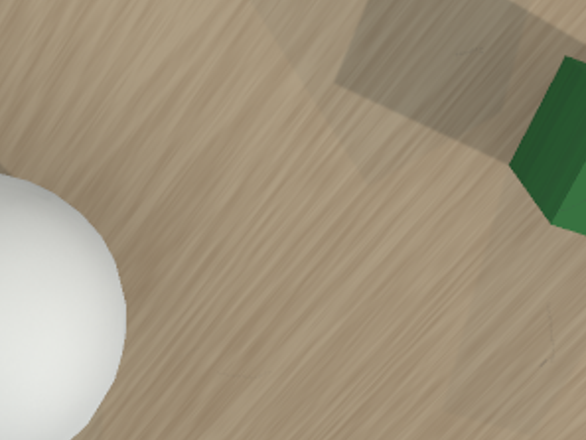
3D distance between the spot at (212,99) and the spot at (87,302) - 59mm
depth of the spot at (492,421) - 258mm
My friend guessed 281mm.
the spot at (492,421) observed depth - 258mm
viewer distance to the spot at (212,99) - 206mm
